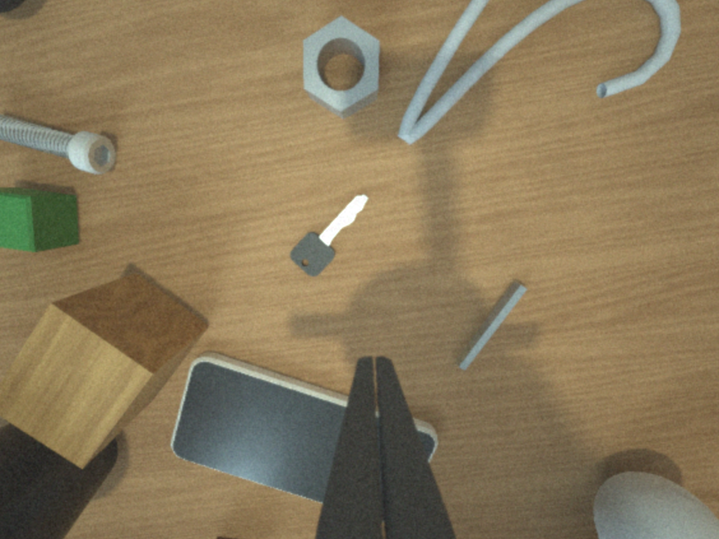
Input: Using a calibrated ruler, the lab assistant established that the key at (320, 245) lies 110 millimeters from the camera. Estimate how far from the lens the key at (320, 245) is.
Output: 110 millimeters
